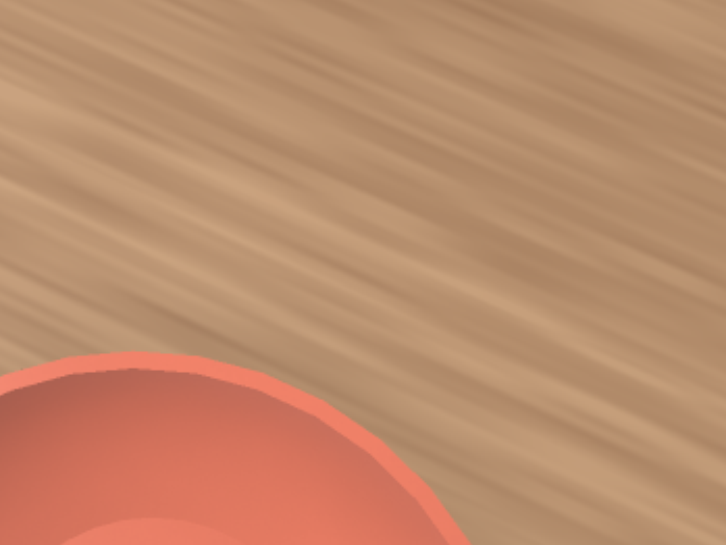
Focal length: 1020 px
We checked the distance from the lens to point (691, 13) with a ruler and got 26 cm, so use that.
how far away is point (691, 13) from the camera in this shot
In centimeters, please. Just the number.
26
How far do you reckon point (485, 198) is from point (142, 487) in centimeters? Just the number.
10.4
